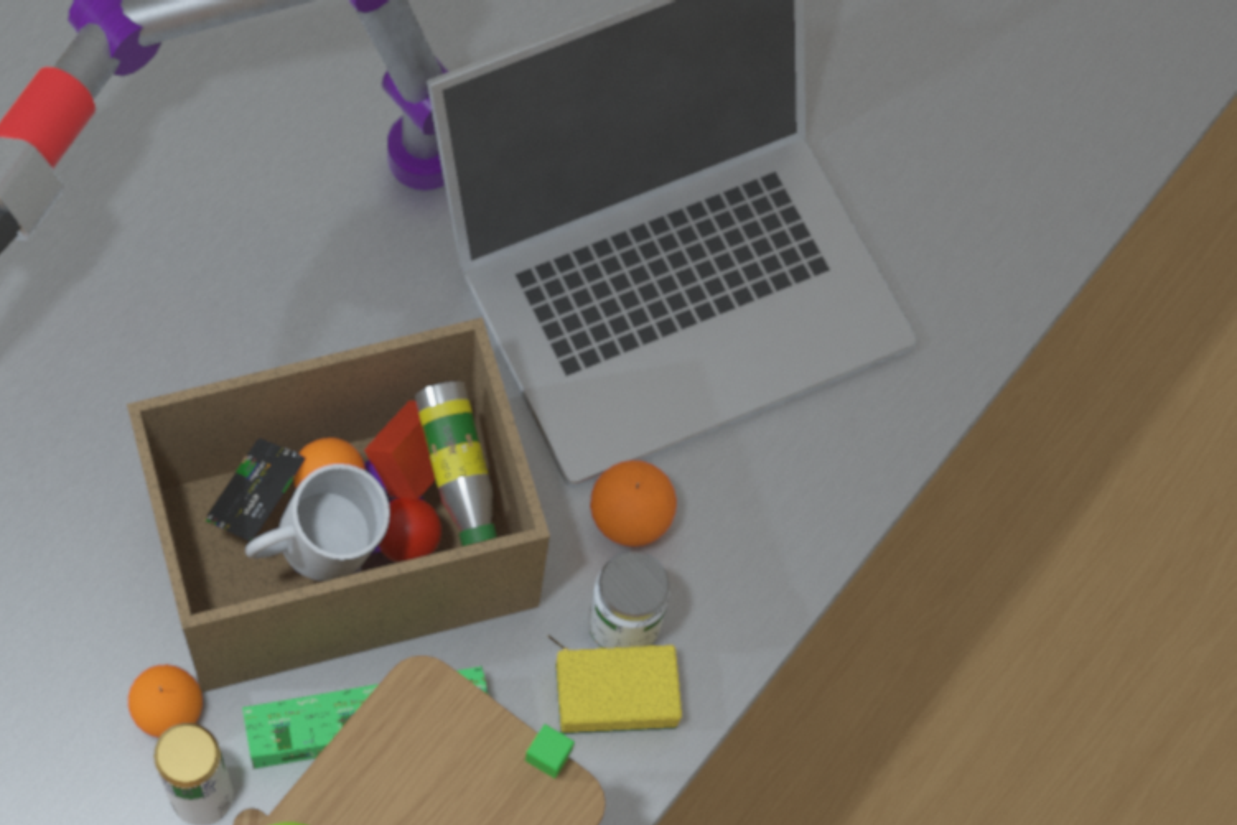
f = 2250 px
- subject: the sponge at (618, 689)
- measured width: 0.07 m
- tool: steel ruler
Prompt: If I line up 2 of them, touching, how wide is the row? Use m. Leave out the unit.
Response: 0.14

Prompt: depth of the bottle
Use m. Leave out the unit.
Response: 1.81

